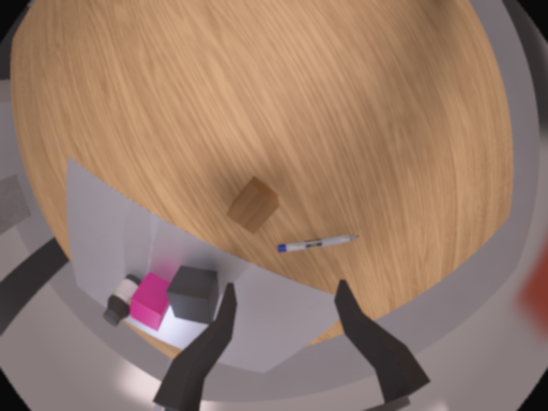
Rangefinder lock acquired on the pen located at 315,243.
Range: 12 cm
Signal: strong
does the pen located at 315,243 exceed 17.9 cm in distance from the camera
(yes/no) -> no
